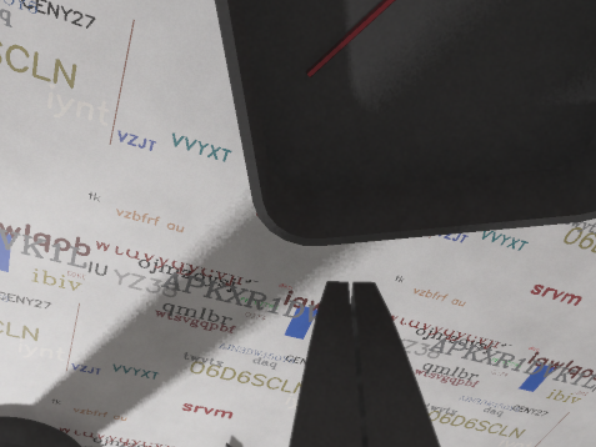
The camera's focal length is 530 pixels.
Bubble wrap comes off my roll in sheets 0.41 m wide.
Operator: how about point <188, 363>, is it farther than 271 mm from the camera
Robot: yes
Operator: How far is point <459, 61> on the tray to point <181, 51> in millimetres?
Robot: 114
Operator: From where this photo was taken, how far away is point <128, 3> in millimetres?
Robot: 206
